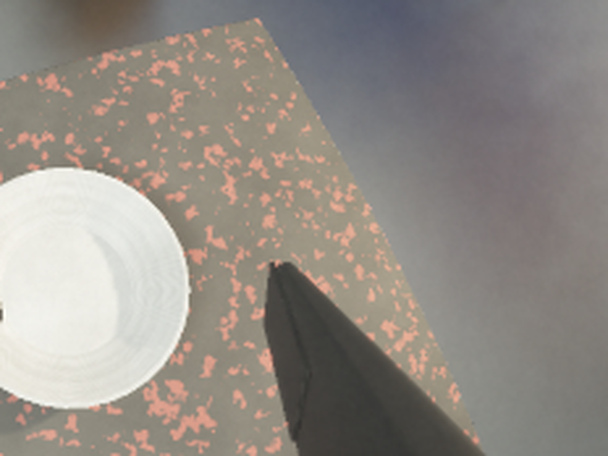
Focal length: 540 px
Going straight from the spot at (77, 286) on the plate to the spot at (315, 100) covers 1.24 m.
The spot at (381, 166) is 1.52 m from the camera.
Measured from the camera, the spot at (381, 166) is 1.52 m away.
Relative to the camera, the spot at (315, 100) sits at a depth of 1.49 m.
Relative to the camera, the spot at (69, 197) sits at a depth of 0.32 m.
